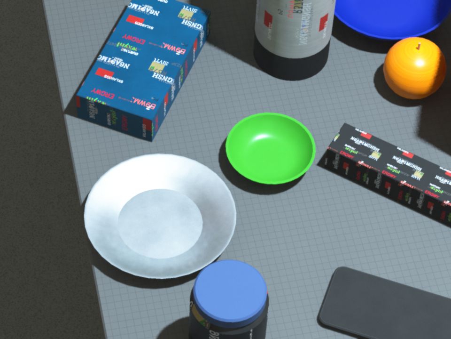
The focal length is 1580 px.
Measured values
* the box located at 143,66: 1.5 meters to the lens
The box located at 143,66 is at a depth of 1.5 meters.
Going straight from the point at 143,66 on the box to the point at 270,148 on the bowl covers 0.14 meters.
